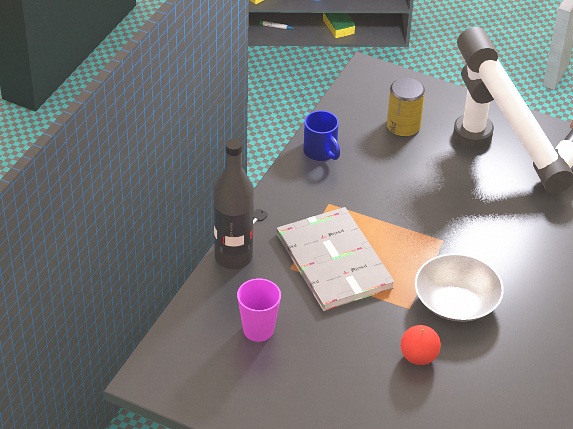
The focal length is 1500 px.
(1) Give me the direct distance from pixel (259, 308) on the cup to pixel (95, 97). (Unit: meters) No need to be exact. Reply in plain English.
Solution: roughly 0.5 m
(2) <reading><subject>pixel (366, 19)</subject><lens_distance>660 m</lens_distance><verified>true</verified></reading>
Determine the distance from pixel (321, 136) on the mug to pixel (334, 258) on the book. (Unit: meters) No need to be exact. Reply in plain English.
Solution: approx 0.3 m
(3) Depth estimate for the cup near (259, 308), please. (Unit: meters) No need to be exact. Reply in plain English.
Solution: Looks like 2.8 m.
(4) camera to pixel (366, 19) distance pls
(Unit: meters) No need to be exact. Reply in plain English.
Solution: It looks closer to 4.7 m, so I'd double-check that 660 m.
